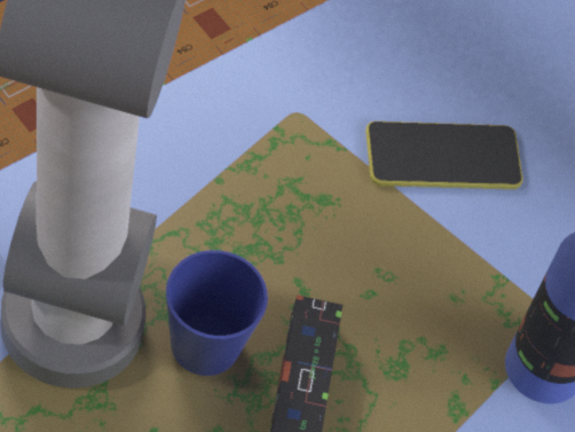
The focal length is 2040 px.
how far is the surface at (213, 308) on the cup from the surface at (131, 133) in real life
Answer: Just about 1.3 ft.
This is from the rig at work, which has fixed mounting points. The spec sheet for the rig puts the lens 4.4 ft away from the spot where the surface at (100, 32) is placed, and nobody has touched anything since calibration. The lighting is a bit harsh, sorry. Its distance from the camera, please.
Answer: That's 4.4 ft.
